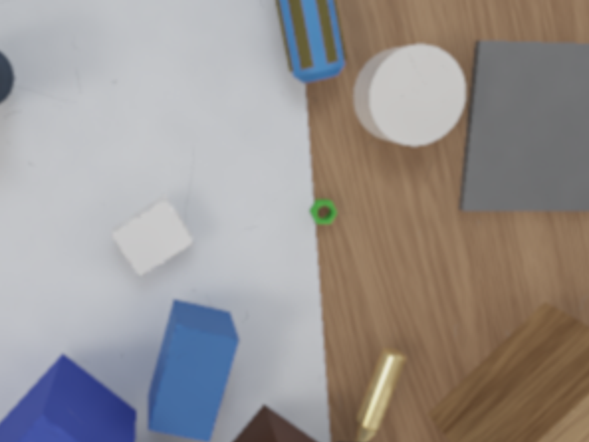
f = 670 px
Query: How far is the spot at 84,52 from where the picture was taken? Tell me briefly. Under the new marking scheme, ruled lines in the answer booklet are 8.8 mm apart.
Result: Depth: 252 mm.
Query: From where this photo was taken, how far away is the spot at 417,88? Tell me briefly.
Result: Roughly 262 mm from the viewpoint.
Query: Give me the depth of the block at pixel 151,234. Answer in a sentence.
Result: It's about 258 mm away.
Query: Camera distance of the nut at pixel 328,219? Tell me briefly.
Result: About 280 mm.
